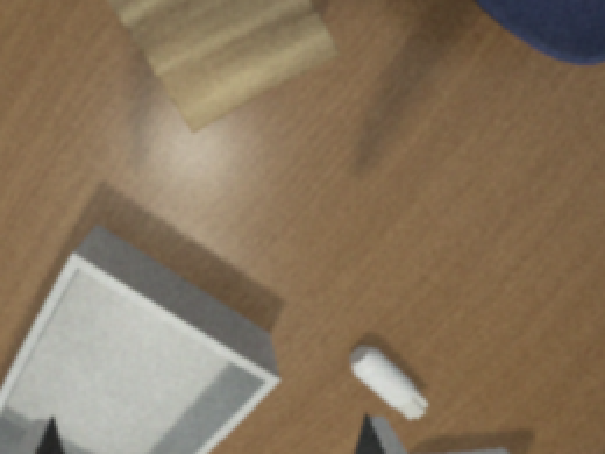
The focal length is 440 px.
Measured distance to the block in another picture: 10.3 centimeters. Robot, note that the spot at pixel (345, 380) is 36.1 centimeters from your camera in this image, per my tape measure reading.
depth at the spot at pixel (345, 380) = 36.1 centimeters
